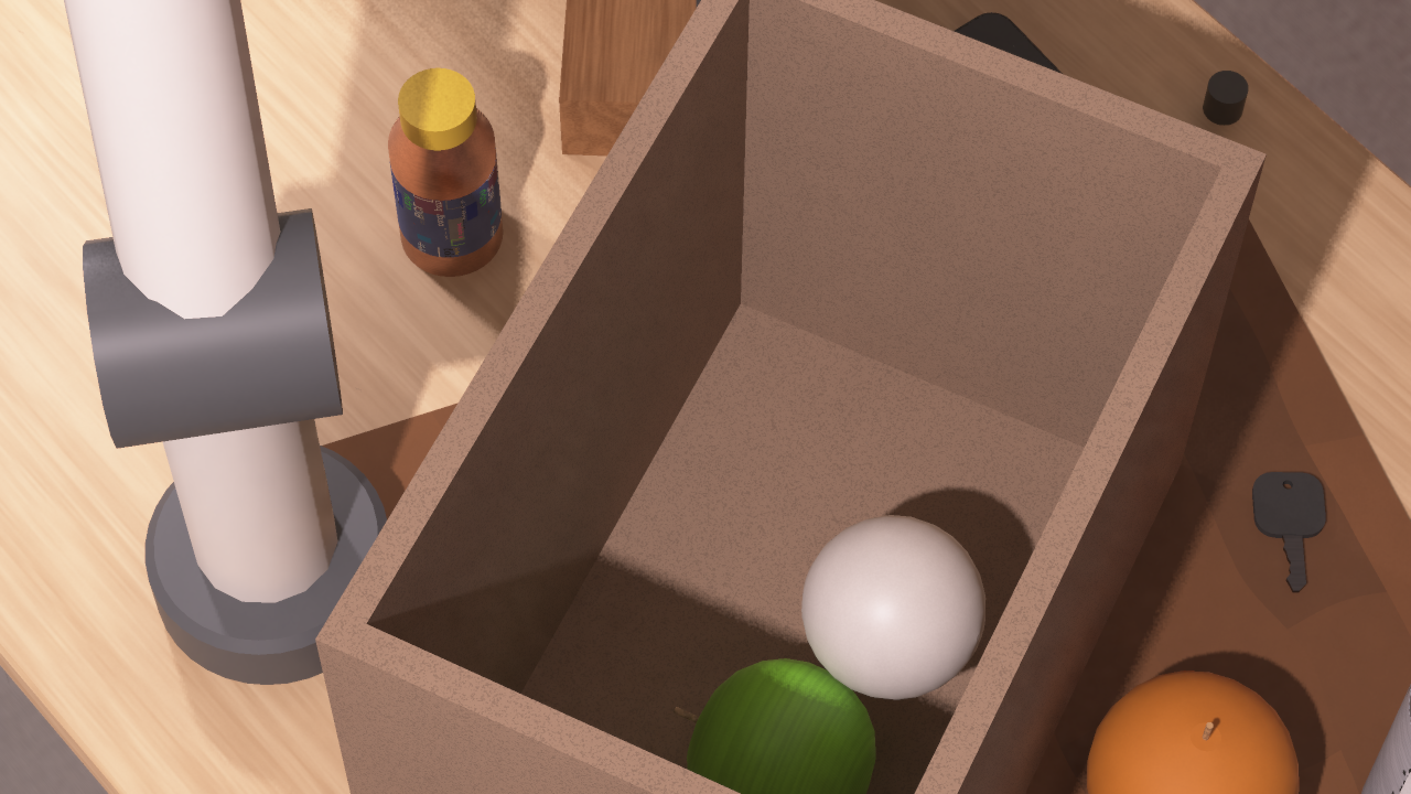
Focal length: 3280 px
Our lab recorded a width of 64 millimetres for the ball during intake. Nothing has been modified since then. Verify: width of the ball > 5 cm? yes
